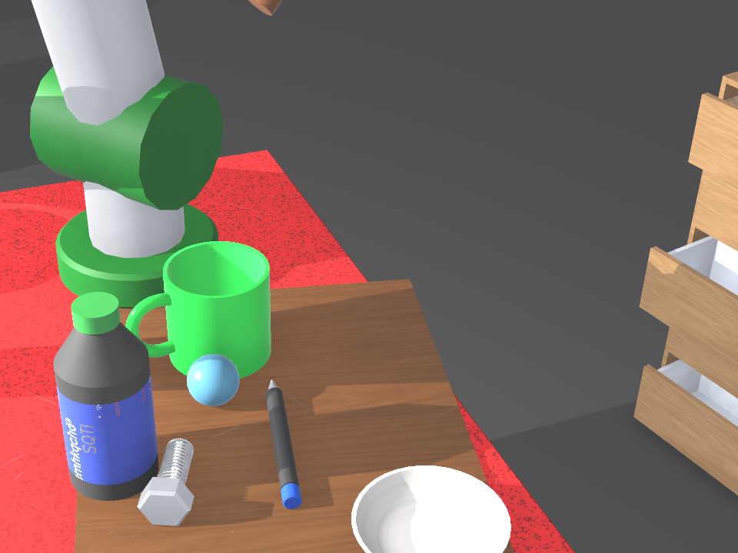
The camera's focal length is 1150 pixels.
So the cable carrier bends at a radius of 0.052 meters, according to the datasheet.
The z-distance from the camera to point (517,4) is 3.87 meters.
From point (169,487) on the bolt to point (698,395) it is 1.53 meters.
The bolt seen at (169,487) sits 0.76 meters from the camera.
